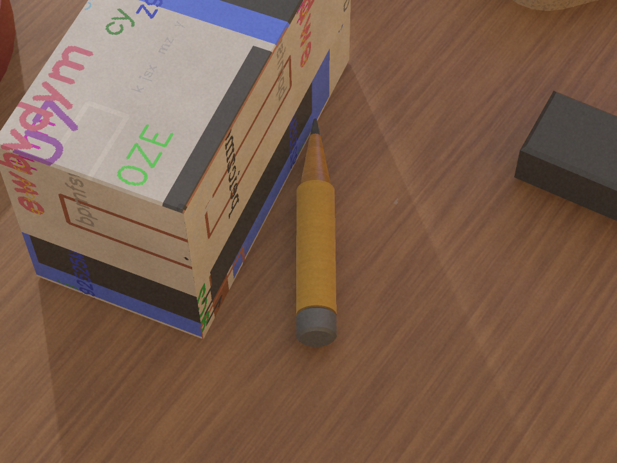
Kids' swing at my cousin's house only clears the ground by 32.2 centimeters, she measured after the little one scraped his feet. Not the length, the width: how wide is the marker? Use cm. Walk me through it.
Depth ≈ 45.4 cm
Endpoints: (296, 232), (335, 232)
Apparent span = 335 − 296 = 39 px
Focal length ≈ 1360 px
True span = depth × apparent span / focal length = 45.4 × 39 / 1360 = 1.3 cm
